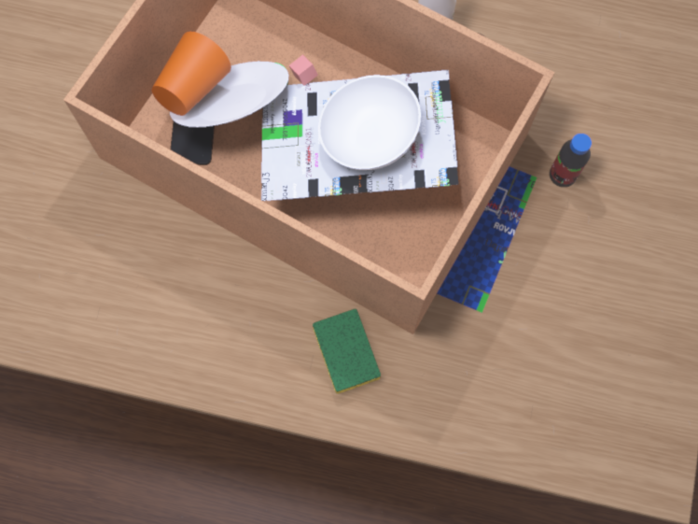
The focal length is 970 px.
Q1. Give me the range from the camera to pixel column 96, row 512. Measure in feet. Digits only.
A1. 7.1

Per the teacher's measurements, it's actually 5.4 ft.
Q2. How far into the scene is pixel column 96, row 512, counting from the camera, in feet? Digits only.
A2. 5.4

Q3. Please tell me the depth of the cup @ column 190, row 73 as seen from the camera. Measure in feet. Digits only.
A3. 3.7

